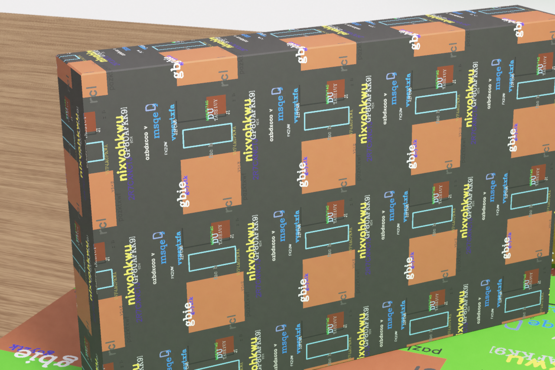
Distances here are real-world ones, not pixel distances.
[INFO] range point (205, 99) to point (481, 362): 242 mm
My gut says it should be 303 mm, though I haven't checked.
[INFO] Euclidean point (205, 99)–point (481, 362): 242 mm
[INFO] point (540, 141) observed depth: 698 mm
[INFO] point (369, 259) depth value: 670 mm
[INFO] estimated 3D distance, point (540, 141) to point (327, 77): 161 mm
